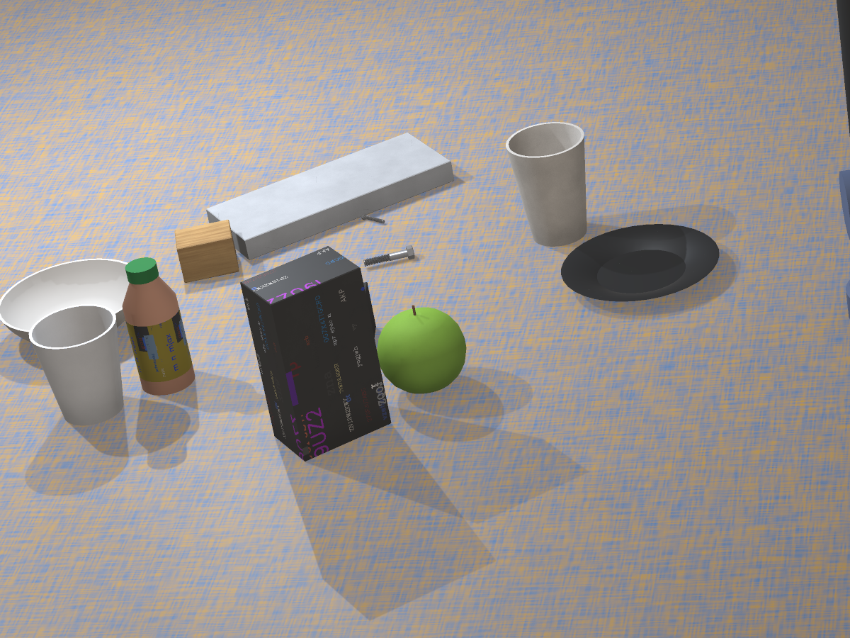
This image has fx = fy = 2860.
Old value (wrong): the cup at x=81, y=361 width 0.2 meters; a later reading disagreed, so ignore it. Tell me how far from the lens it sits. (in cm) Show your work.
Real size: about 7.2 cm
Endpoints: (42, 368), (119, 361)
Apparent size = sqrt((119 - 42)^2 + (368 - 361)^2) = 77 px
Depth = focal length * real size / apparent size = 2860 * 7.2 / 77 = 267.4 cm
